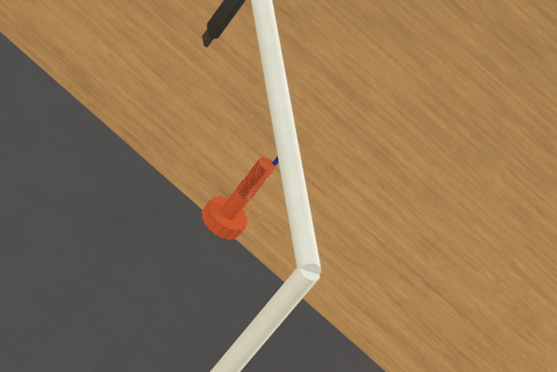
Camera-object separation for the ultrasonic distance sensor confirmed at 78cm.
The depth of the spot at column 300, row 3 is 317.4cm.
